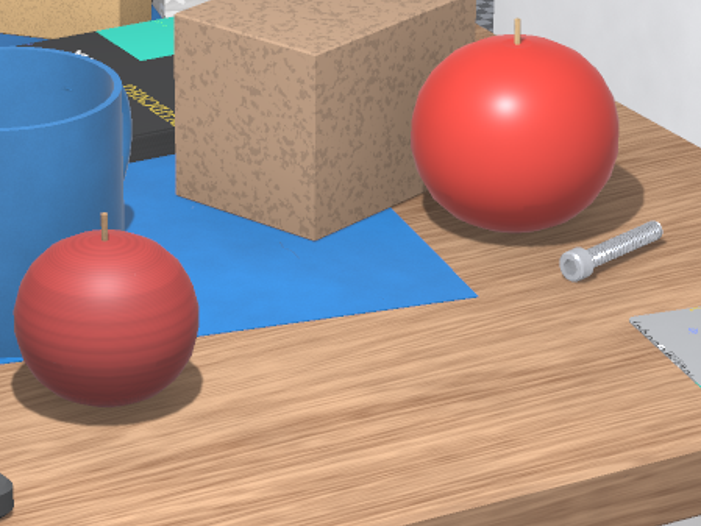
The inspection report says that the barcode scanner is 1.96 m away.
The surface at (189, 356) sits 1.38 m from the camera.
